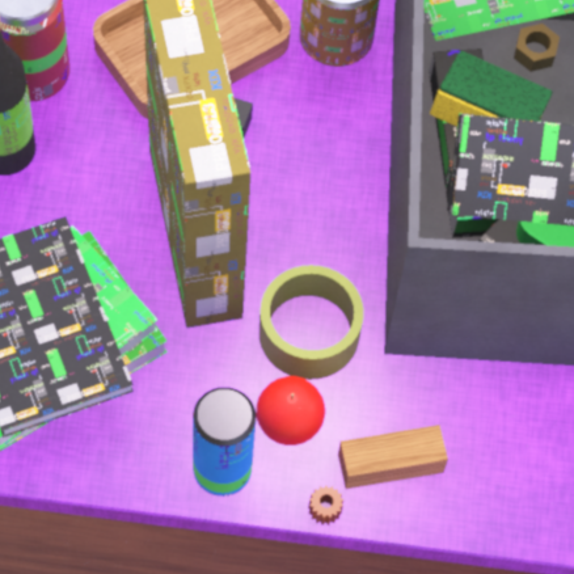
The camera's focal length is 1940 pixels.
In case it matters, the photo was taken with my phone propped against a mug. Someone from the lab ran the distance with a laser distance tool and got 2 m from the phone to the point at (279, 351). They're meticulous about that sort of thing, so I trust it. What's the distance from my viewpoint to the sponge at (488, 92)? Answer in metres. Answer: The depth is 2.1 m.
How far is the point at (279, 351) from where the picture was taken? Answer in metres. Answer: Using the given value, 2 m.
